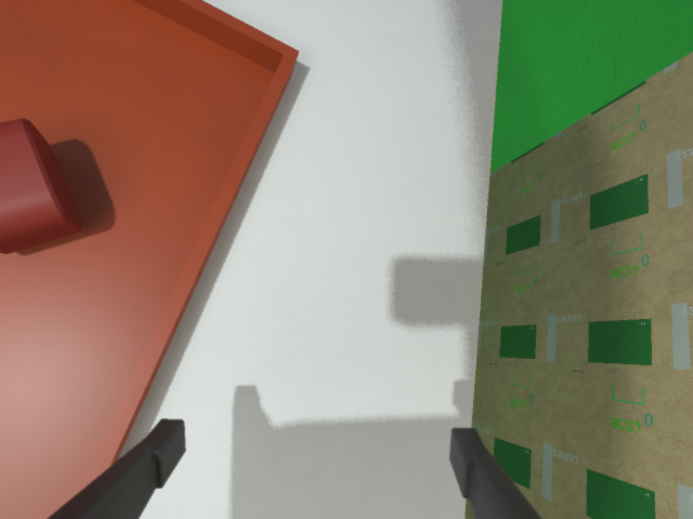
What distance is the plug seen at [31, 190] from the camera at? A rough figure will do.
15 cm.

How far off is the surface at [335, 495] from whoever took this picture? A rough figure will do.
20 cm.

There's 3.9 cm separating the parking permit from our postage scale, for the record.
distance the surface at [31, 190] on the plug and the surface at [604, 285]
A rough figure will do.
53 cm.

